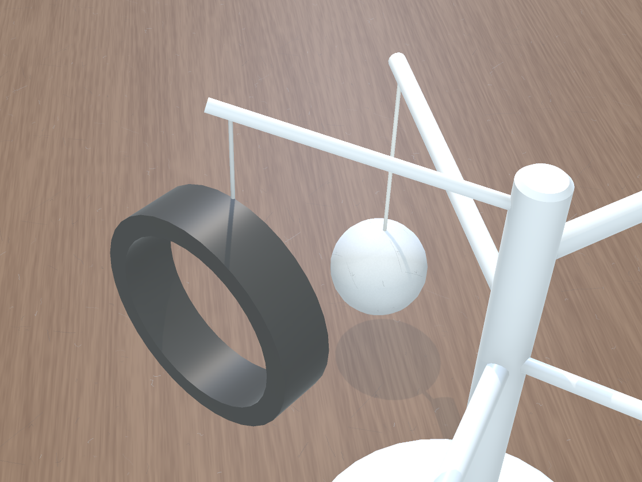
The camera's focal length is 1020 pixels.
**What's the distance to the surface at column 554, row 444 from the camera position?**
Estimated at 0.586 m.

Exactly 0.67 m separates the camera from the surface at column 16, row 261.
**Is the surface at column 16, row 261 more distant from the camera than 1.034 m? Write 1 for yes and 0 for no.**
0

